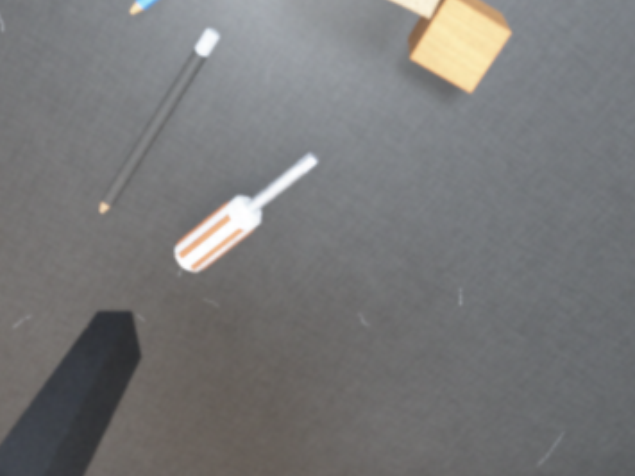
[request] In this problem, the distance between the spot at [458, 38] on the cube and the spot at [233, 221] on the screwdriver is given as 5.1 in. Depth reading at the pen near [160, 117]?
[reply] The camera is 12.5 in from the pen near [160, 117].
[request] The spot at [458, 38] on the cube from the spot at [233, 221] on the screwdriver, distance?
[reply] 5.1 in, as you mentioned.
